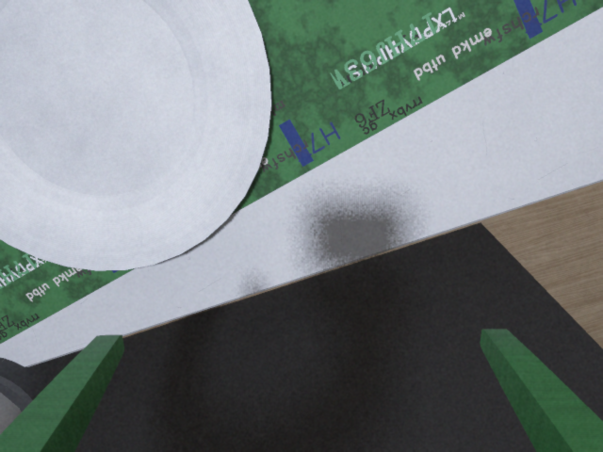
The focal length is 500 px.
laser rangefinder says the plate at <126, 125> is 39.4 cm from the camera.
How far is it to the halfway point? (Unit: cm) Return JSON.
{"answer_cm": 19.7}

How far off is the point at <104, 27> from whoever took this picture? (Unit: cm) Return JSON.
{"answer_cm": 37.1}

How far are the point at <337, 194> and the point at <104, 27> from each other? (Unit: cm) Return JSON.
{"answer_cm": 21.8}

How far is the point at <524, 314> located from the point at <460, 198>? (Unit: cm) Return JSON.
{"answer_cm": 72.8}

